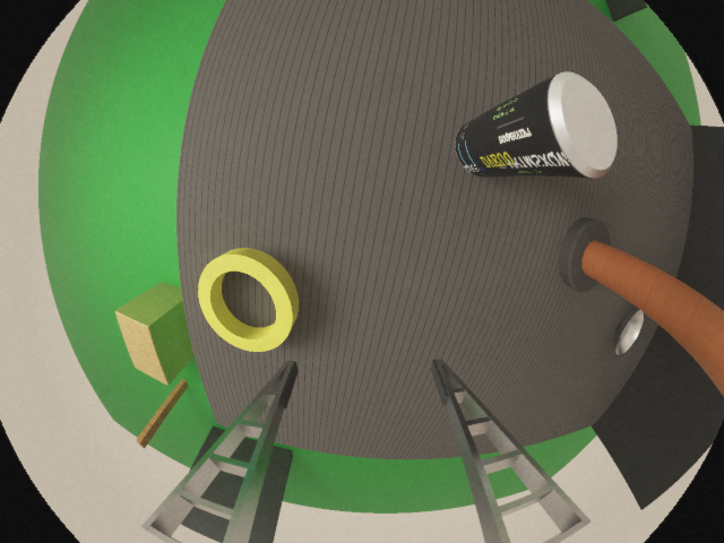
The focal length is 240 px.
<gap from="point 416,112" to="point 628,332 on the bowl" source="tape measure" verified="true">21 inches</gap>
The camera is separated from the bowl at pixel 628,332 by 10 inches.
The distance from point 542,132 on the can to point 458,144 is 4 inches.
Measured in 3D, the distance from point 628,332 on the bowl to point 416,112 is 21 inches.
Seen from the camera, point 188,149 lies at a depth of 7 inches.
